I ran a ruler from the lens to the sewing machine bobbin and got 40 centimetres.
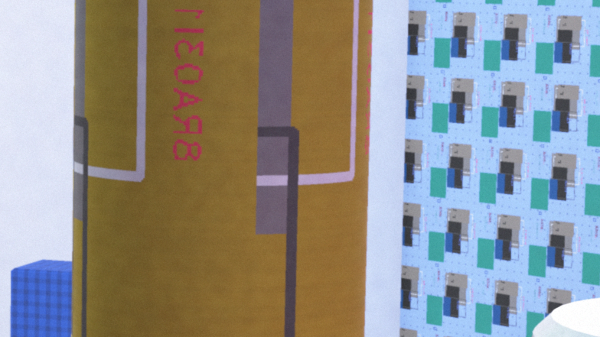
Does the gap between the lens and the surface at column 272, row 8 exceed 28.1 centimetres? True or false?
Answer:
True
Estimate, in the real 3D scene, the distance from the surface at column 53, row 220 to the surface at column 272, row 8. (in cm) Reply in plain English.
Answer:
Around 392.1 centimetres, point to point.
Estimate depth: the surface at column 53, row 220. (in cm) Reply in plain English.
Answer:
About 422 centimetres from the camera.
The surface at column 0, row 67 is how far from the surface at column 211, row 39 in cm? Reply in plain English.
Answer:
I'd say 381.1 centimetres.
